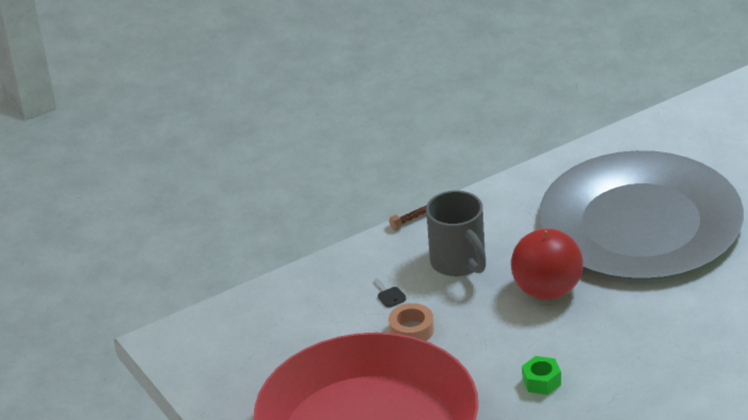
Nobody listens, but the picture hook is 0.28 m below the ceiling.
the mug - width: 0.06 m.
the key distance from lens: 2.61 m.
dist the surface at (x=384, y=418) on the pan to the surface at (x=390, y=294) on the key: 0.21 m.
